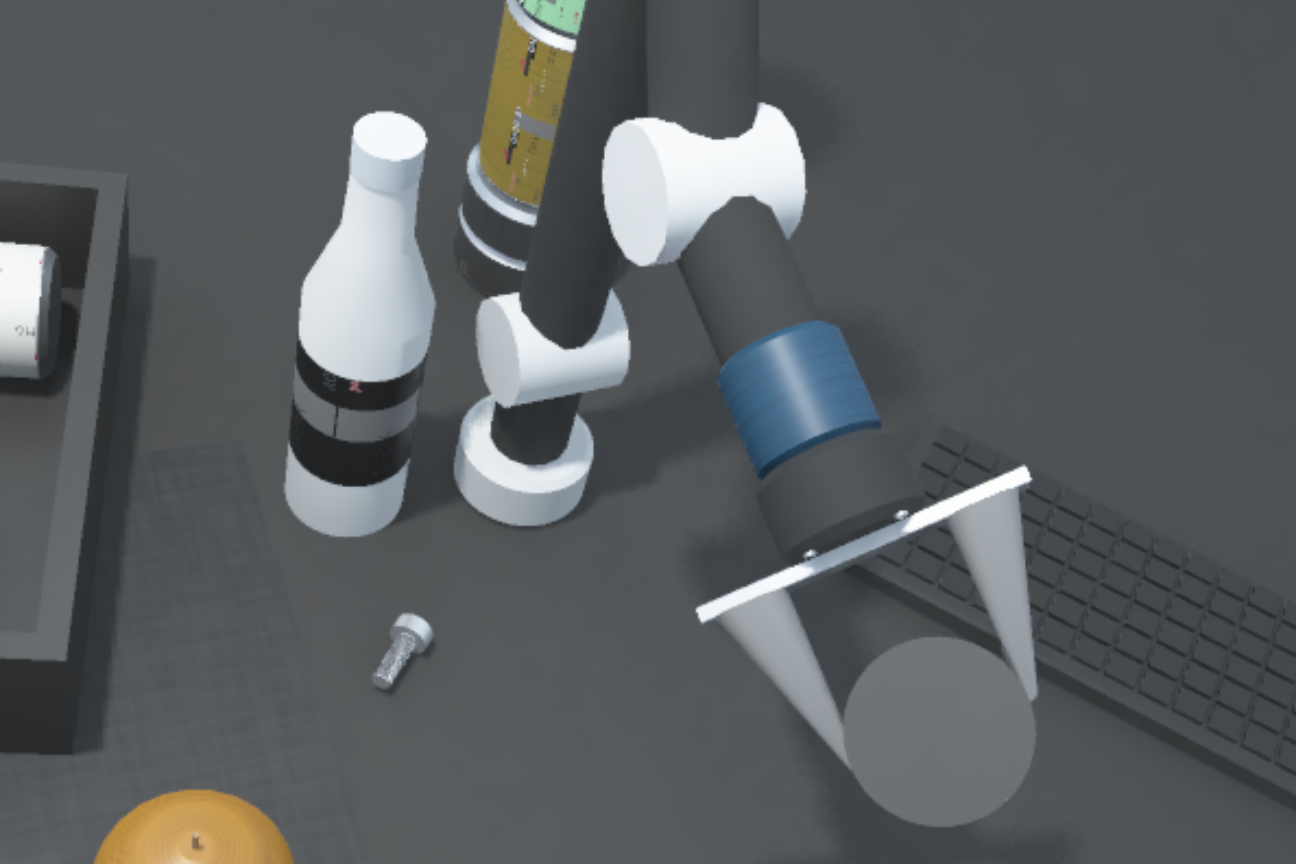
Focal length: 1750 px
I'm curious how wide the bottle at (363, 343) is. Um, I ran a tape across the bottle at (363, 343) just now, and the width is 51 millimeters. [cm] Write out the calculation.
Actual size = 5.1 cm (given)
There's nothing to calculate: the width is 5.1 cm.
